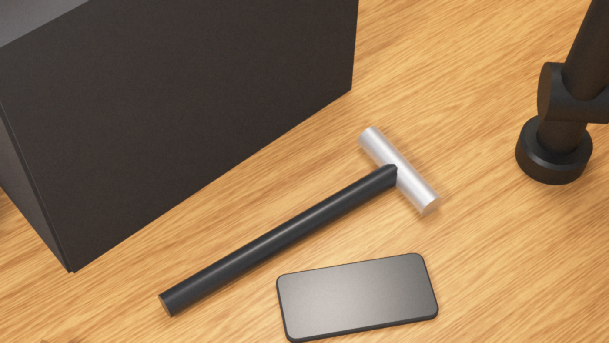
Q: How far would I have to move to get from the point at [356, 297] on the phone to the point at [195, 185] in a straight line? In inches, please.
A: 8.1
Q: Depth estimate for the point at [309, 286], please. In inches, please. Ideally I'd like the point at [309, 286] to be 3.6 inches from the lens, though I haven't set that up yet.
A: 33.4
